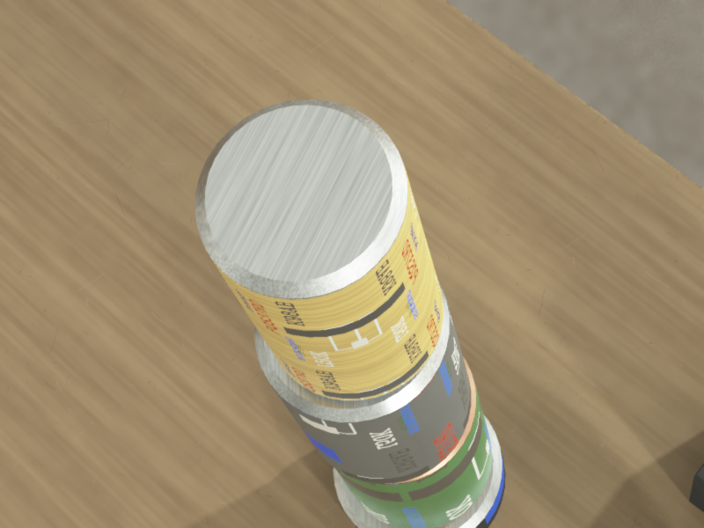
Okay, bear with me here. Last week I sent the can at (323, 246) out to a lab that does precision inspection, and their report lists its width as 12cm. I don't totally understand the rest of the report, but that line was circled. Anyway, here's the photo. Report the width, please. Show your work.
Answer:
Physical size ≈ 12.0 cm, as given
So the width is 12.0 cm.
